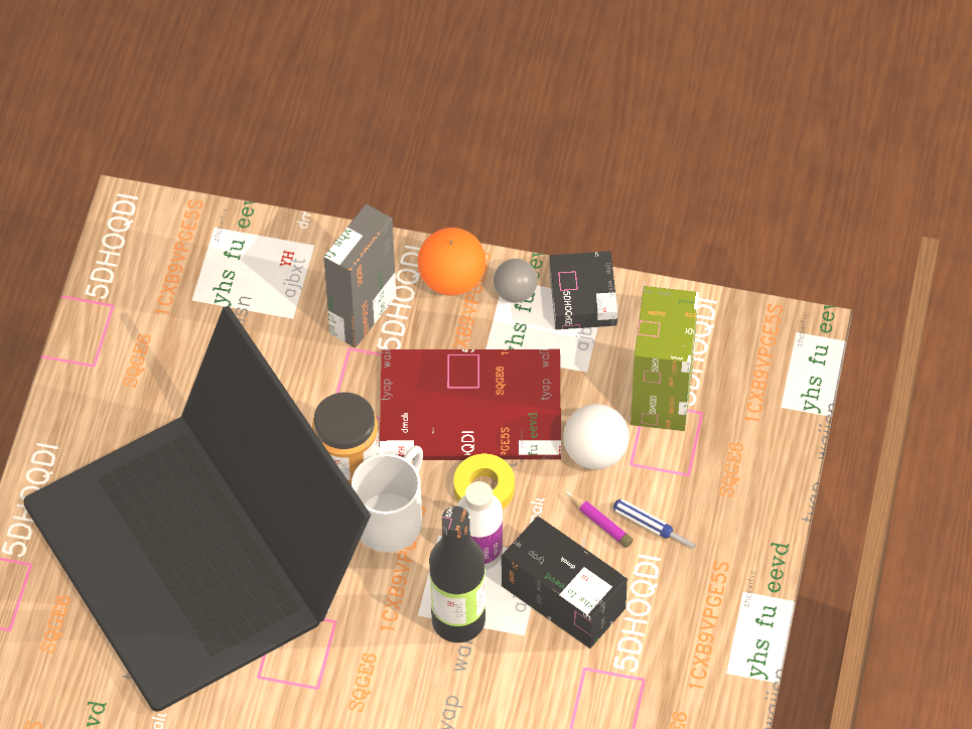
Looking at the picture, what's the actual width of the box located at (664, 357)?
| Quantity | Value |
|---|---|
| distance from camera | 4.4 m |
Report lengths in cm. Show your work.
Distance from the camera = 440.0 cm (as stated)
Endpoints: (635, 355), (693, 361)
Apparent span = √((693 − 635)² + (361 − 355)²) = 58 px
Focal length ≈ 3830 px
True span = distance from the camera × apparent span / focal length = 440.0 × 58 / 3830 = 6.7 cm
